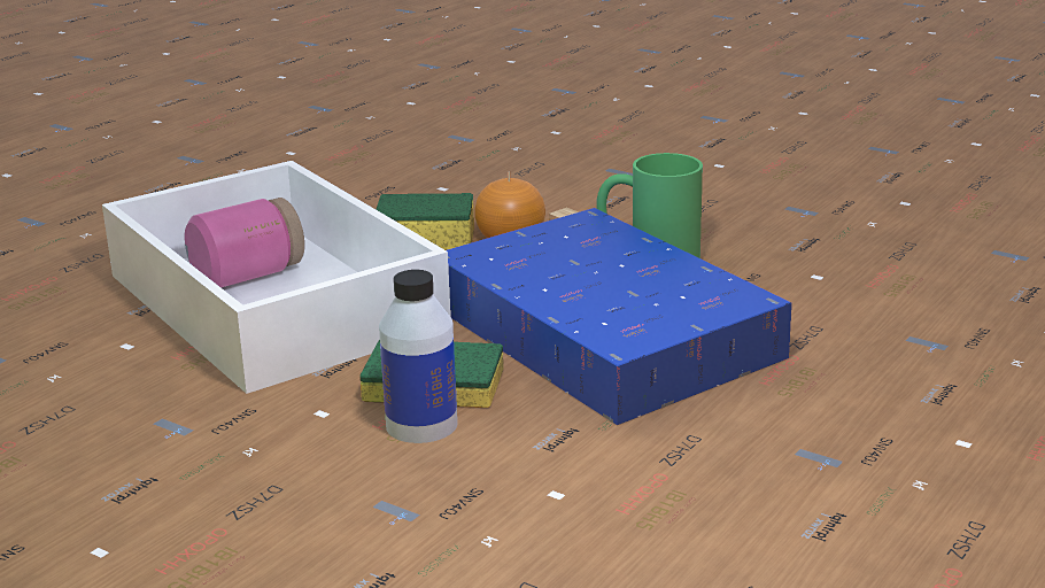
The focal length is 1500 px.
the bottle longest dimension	13.7 cm
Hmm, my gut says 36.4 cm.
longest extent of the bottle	13.7 cm
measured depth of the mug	141.6 cm
